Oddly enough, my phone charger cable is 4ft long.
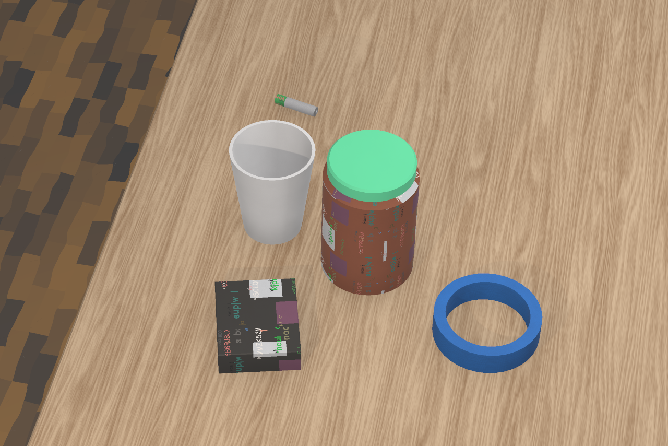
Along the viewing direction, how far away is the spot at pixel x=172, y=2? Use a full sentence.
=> The depth of the spot at pixel x=172, y=2 is 11.2ft.
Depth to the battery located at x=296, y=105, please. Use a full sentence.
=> The depth of the battery located at x=296, y=105 is 6.1ft.
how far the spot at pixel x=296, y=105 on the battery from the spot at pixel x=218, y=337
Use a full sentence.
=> The spot at pixel x=296, y=105 on the battery and the spot at pixel x=218, y=337 are 1.1ft apart.
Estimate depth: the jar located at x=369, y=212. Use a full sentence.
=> The depth of the jar located at x=369, y=212 is 5.2ft.
